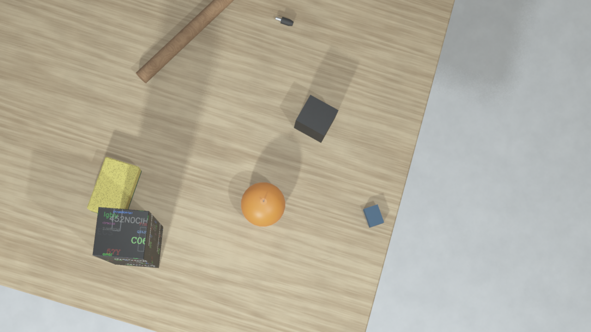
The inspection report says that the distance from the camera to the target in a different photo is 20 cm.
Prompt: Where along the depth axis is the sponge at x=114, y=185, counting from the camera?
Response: 129.6 cm

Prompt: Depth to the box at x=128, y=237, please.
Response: 111.5 cm

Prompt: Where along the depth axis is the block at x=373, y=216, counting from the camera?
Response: 133.2 cm

